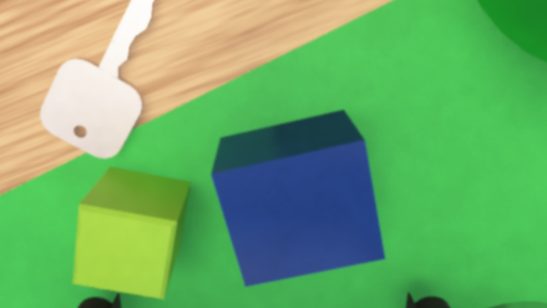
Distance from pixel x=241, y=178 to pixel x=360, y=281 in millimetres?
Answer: Approx. 71mm.
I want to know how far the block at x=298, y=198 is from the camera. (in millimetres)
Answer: Approx. 106mm.
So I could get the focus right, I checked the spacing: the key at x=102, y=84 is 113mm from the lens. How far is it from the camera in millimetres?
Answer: 113mm.
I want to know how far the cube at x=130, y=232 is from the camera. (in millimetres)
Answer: Approx. 106mm.
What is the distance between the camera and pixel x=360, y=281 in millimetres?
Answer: Approx. 145mm.
